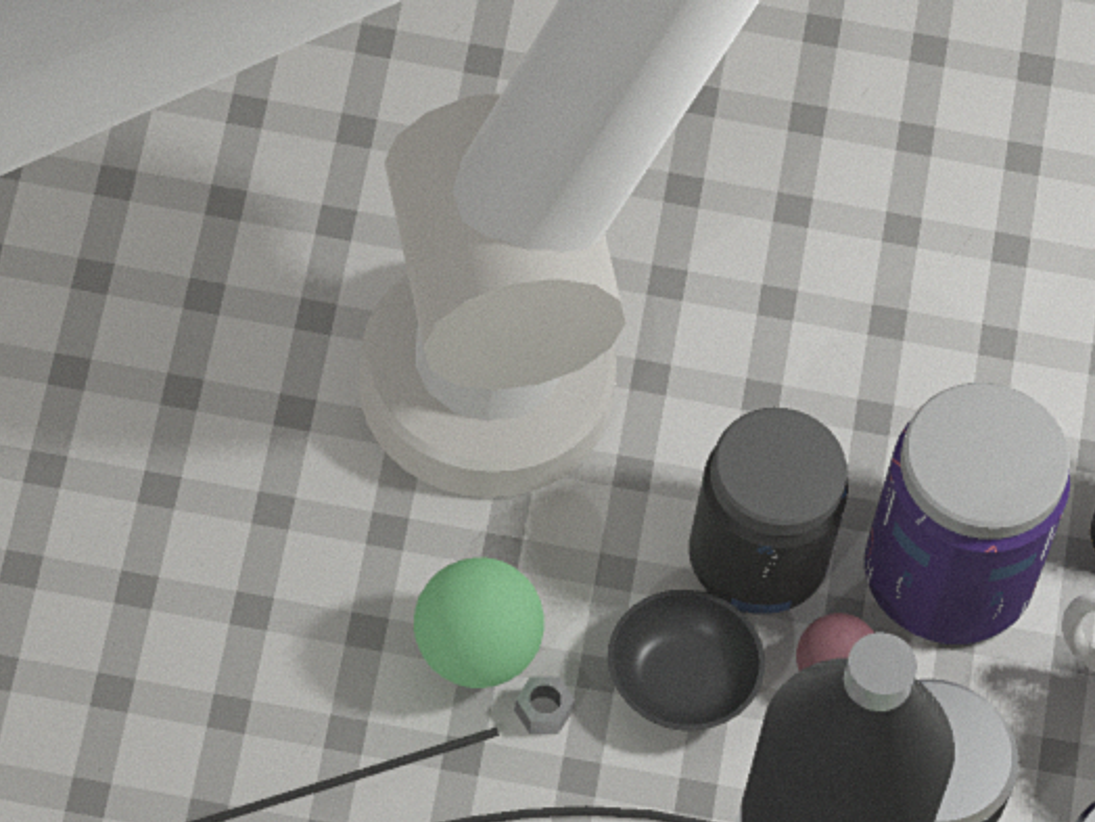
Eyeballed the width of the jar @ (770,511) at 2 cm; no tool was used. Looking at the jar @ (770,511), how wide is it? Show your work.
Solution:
Depth ≈ 229.1 cm
Endpoints: (698, 494), (839, 526)
Apparent size = √((839 - 698)² + (526 - 494)²) = 145 px
Focal length ≈ 4610 px
True size = depth × apparent size / focal length = 229.1 × 145 / 4610 = 7.2 cm
